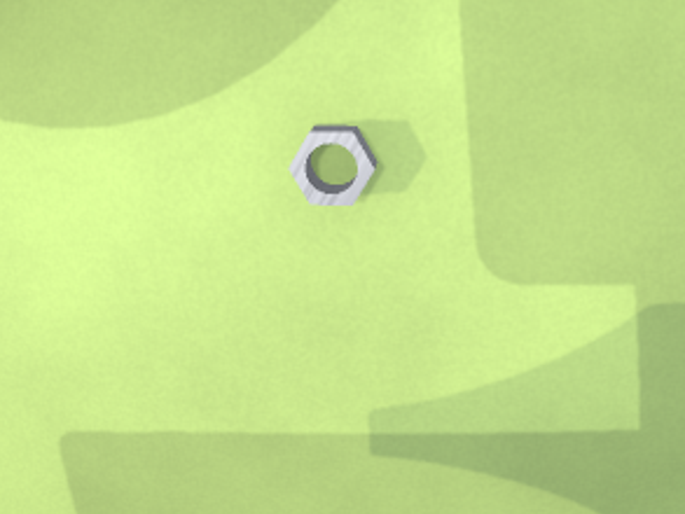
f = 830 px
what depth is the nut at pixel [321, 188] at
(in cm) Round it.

11

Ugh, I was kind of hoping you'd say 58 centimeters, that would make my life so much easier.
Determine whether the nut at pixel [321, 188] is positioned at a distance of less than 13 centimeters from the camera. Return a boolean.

true

